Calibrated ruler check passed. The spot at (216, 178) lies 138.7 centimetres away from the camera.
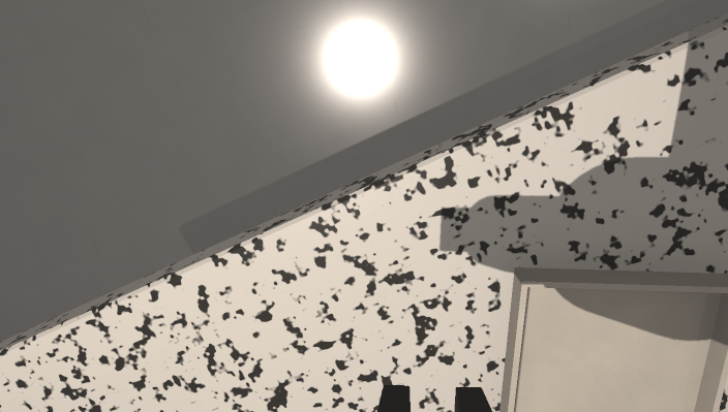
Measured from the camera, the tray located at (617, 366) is 41.5 centimetres away.
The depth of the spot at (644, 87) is 36 centimetres.
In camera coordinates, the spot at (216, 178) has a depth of 138.7 centimetres.
